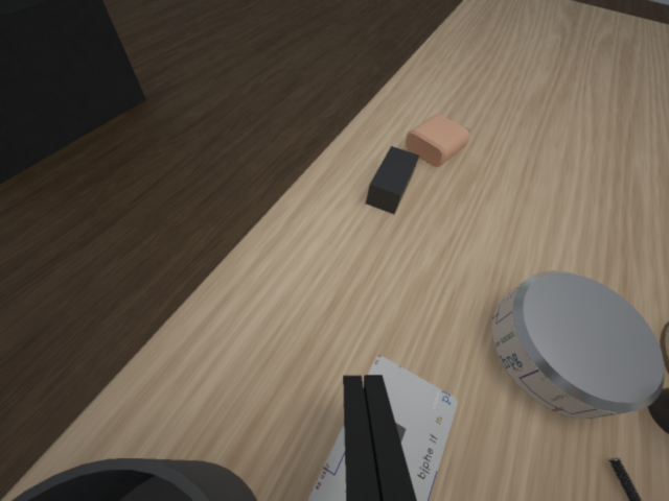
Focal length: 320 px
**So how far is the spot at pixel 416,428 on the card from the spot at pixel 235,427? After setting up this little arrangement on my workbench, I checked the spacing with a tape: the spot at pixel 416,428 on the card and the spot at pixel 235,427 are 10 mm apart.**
Roughly 10.1 cm. The 10 mm figure must have the wrong number or unit.

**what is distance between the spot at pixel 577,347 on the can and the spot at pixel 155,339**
~24.9 cm.

